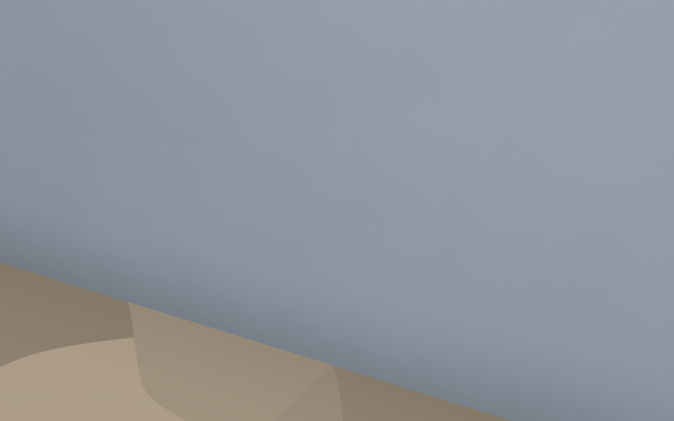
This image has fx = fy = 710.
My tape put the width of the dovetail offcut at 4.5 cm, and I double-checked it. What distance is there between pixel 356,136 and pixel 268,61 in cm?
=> 3.6
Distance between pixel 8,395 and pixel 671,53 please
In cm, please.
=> 24
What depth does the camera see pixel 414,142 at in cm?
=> 21.7
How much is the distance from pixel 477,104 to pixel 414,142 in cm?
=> 2.3
